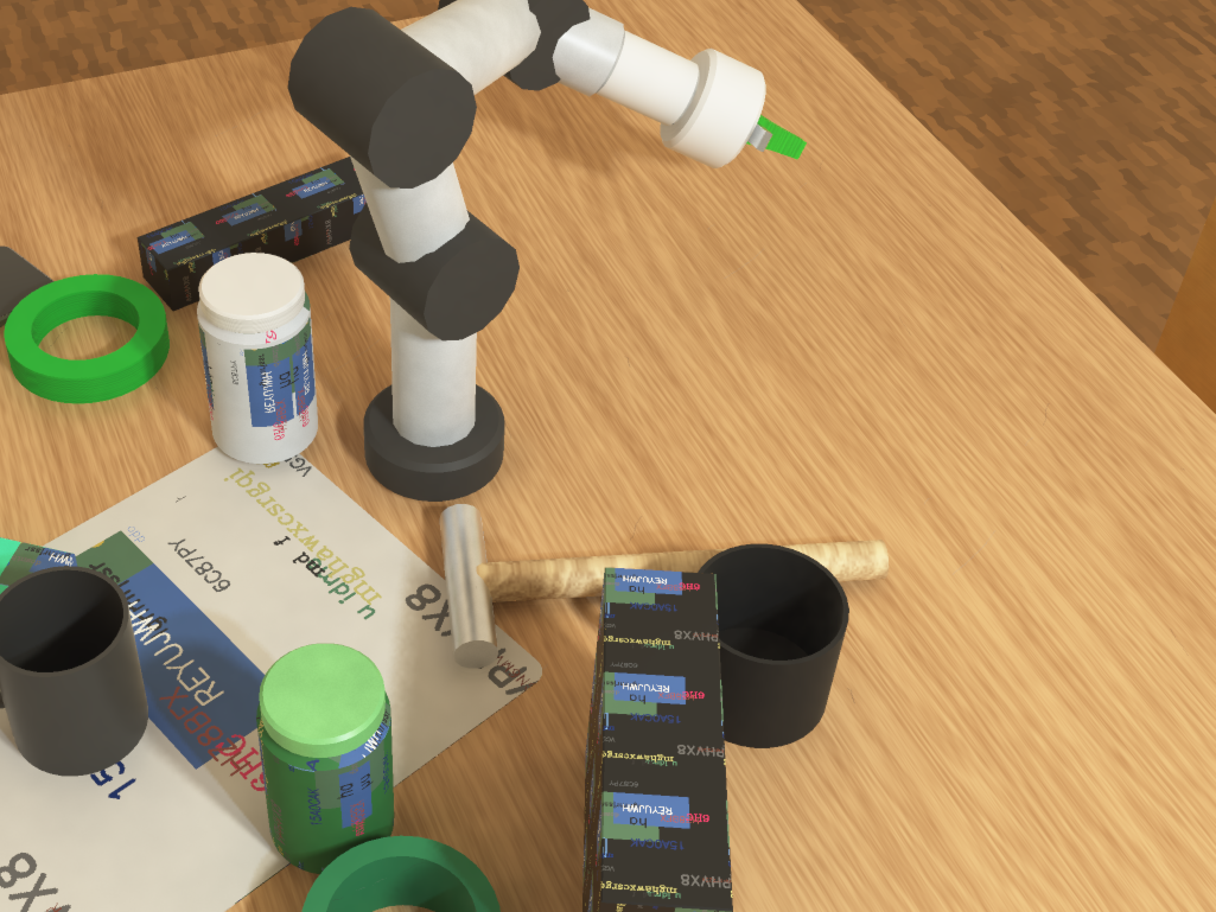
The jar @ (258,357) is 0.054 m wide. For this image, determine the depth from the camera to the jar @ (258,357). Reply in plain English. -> It's 0.814 m away.
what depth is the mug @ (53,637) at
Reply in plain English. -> Depth: 0.752 m.
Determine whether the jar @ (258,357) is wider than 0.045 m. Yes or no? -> Yes
